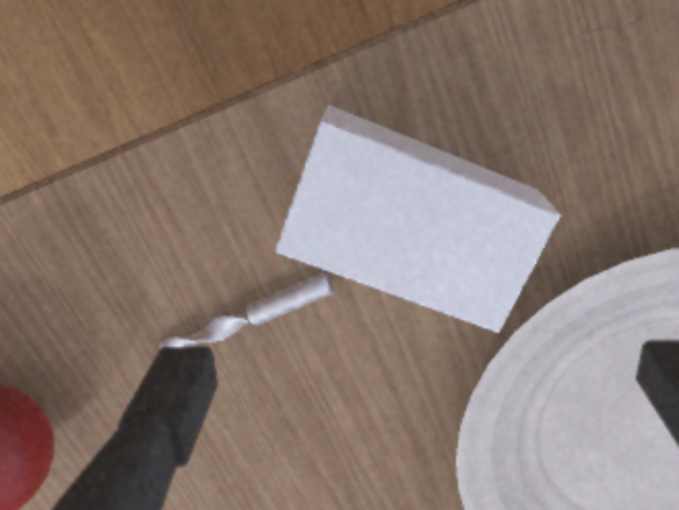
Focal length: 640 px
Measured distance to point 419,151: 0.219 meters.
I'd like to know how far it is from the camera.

0.219 meters

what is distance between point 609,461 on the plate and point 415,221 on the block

approx. 0.157 meters

